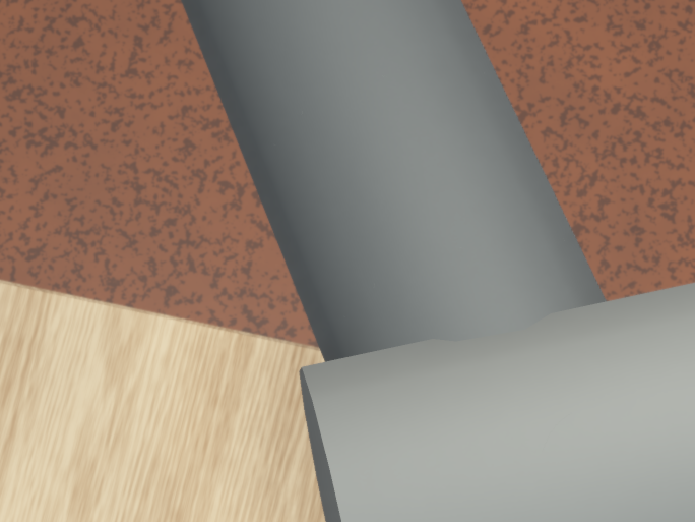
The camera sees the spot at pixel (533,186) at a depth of 24.1 in.
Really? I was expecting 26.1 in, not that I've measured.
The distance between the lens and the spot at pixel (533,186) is 24.1 in.
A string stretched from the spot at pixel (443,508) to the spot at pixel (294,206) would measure 4.2 in.
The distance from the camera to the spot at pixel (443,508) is 21.4 in.
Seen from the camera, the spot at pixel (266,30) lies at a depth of 25.2 in.
